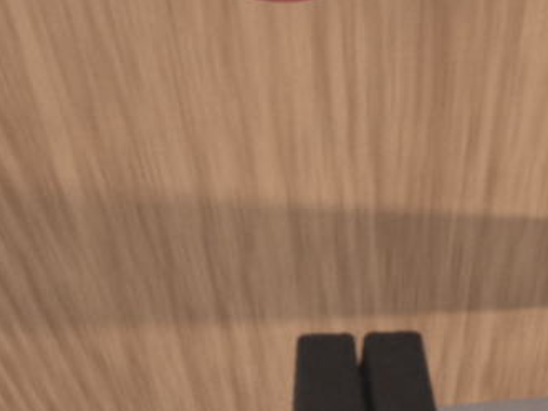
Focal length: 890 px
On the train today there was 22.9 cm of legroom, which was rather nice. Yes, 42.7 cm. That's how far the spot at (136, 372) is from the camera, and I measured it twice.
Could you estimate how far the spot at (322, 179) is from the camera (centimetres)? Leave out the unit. 33.5
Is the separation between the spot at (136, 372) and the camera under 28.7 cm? no
